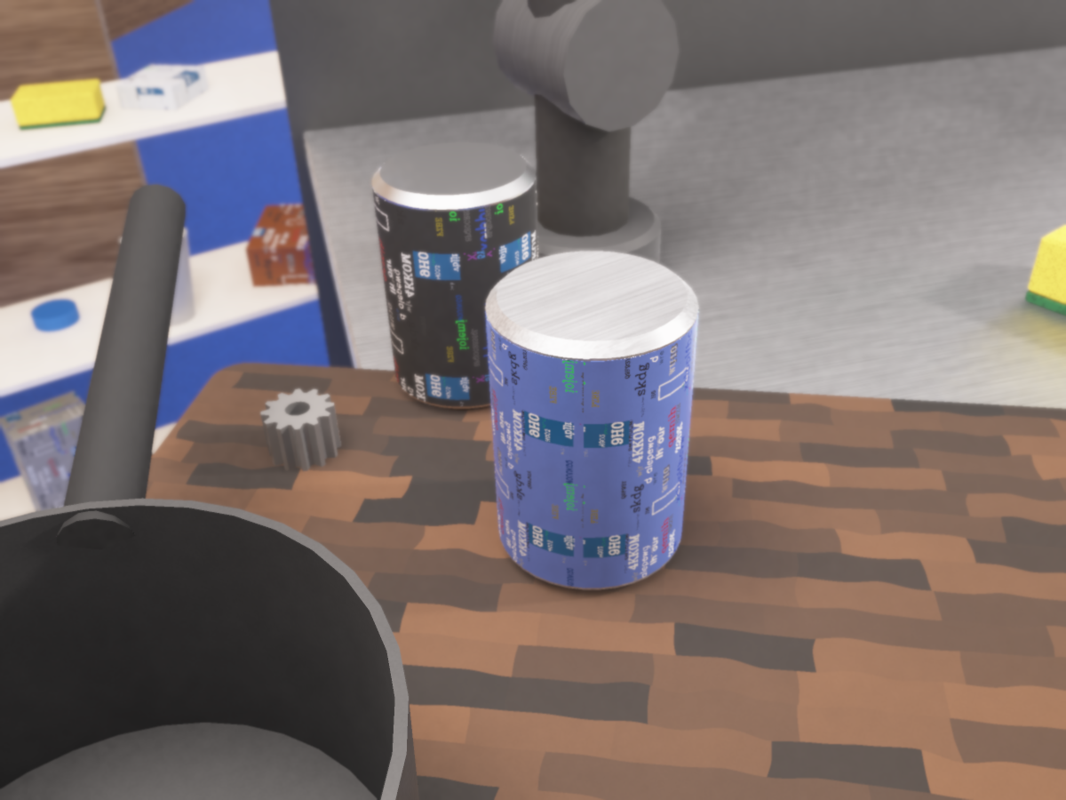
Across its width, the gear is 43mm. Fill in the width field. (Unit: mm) 43mm.
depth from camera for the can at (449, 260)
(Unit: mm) Roughly 581mm.
